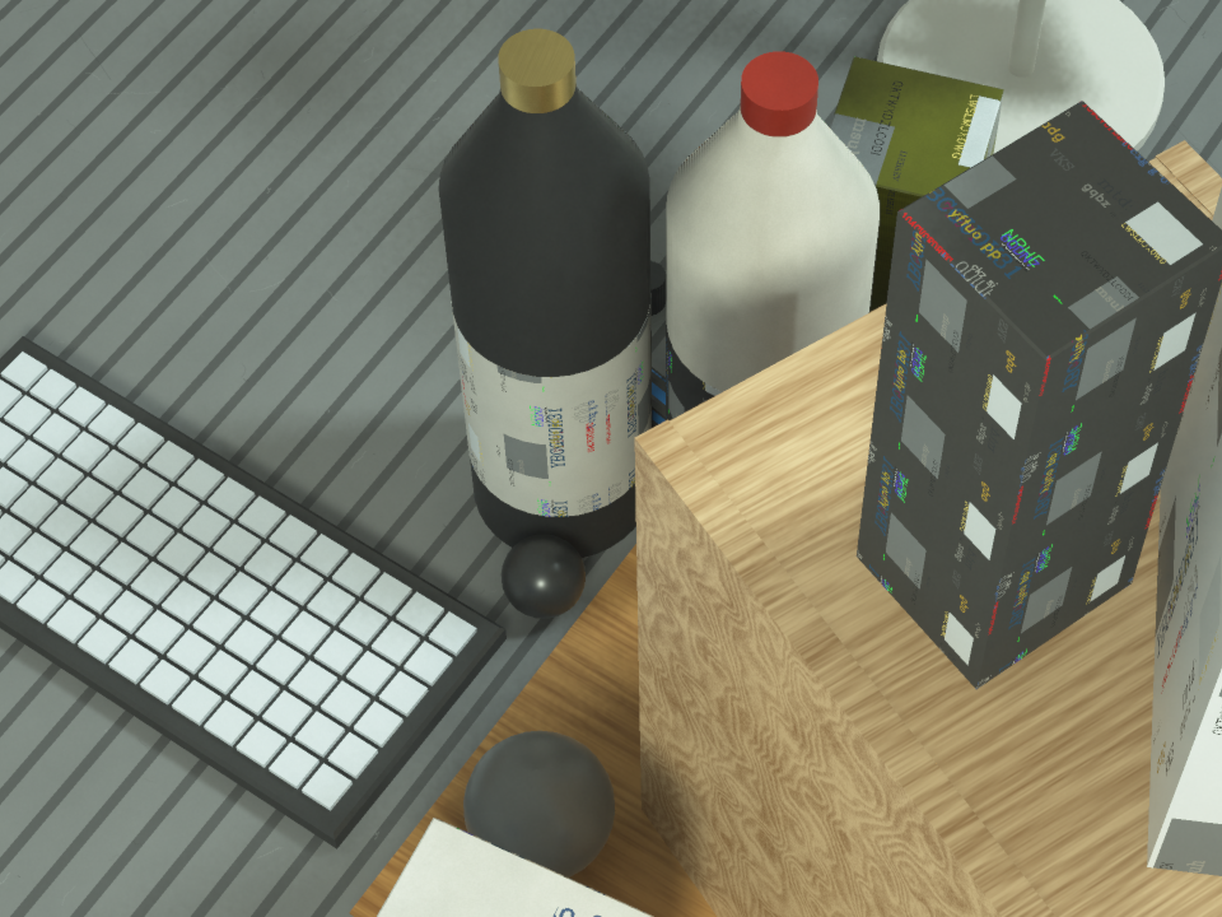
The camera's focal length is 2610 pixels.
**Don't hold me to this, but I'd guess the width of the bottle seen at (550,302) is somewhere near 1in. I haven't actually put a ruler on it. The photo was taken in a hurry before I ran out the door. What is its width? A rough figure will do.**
3in

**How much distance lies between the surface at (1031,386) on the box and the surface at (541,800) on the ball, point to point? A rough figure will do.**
18in

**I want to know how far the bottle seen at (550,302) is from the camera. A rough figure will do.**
43in

